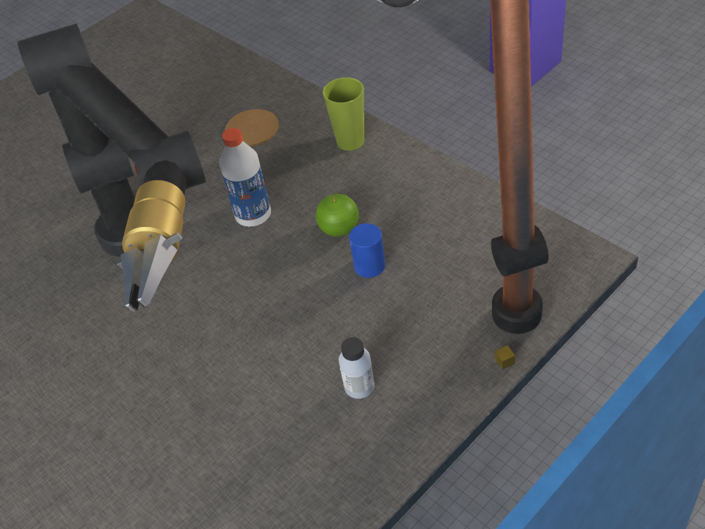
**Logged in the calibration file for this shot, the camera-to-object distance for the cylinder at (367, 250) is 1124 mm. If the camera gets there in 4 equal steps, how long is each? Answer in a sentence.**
That comes to 281 mm.

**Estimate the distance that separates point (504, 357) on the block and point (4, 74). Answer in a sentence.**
Going straight from point (504, 357) on the block to point (4, 74) covers 1958 mm.

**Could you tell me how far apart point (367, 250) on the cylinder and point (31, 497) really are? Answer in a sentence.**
In the real scene, point (367, 250) on the cylinder and point (31, 497) are separated by 470 mm, point to point.

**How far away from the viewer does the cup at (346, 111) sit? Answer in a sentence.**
The camera sees the cup at (346, 111) at a depth of 1260 mm.

